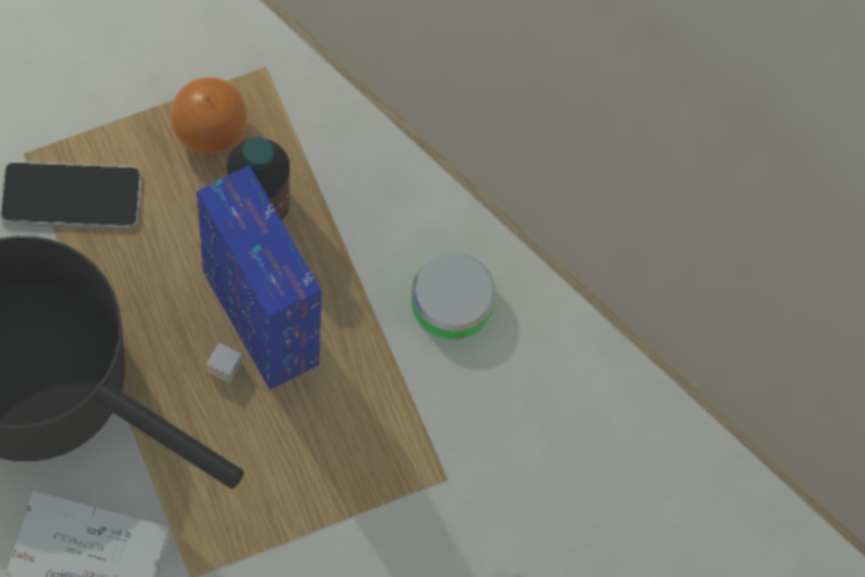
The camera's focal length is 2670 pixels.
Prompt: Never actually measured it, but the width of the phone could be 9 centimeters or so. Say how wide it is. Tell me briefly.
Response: The phone measures 7 centimeters across.

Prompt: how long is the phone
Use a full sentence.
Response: The overall length of the phone works out to 14 centimeters.

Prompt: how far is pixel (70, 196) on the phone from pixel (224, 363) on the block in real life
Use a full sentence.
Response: The 3D distance between pixel (224, 363) on the block and pixel (70, 196) on the phone comes to 25 centimeters.

